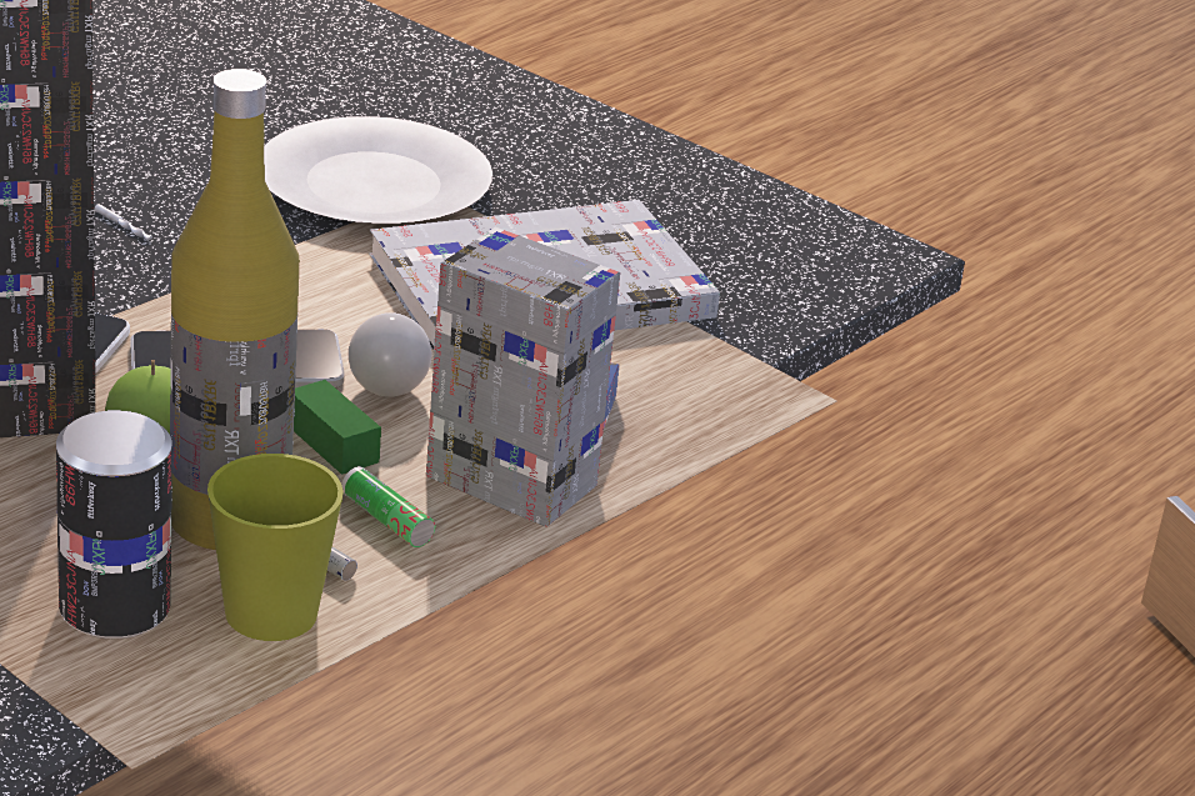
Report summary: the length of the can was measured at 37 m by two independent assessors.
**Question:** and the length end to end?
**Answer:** 37 m can't be right. It looks like about 0.13 m.

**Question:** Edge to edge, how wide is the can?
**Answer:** 0.06 m

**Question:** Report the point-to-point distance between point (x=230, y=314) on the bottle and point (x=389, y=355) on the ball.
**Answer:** 0.24 m

